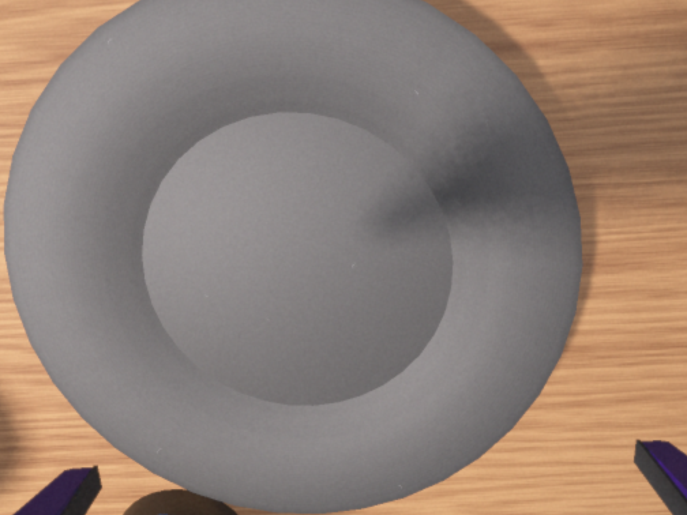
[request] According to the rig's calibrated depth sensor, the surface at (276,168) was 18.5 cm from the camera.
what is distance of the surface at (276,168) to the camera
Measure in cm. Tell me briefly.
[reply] 18.5 cm from the camera.
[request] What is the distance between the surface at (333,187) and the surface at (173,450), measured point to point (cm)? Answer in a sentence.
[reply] I get 11.4 cm.
